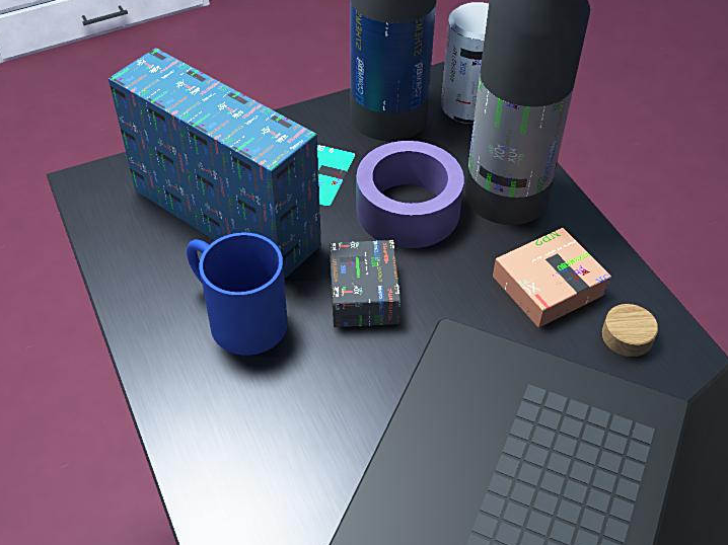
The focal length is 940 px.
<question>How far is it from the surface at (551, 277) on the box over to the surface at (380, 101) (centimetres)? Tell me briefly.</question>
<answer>~27.5 centimetres</answer>
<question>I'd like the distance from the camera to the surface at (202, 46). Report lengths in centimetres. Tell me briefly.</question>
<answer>It's roughly 243.4 centimetres from the lens.</answer>
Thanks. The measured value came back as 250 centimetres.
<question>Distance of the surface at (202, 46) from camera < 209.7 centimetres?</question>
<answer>No.</answer>
